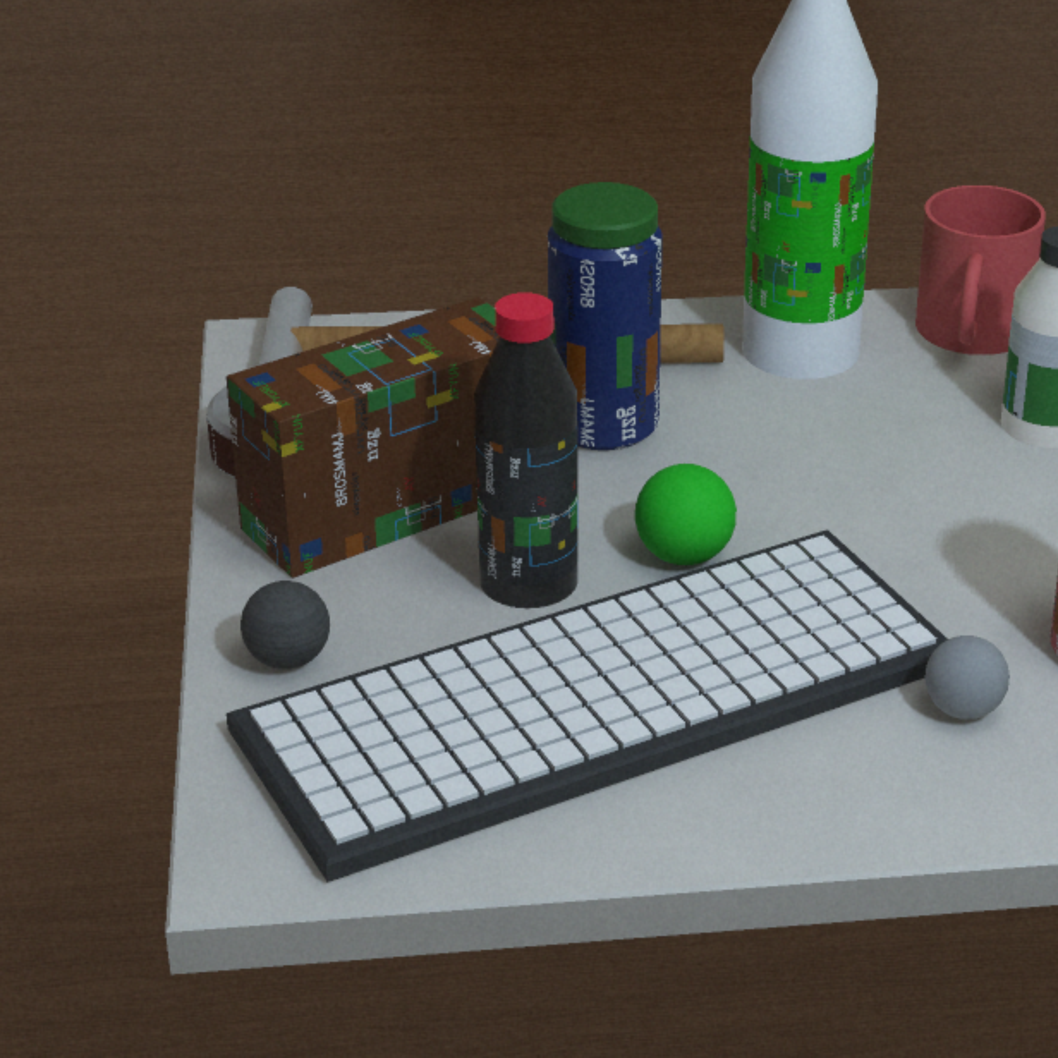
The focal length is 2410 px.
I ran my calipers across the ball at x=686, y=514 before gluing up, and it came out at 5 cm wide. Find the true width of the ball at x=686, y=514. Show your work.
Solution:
Physical size ≈ 5.0 cm (given)
There's nothing to calculate: the width is 5.0 cm.
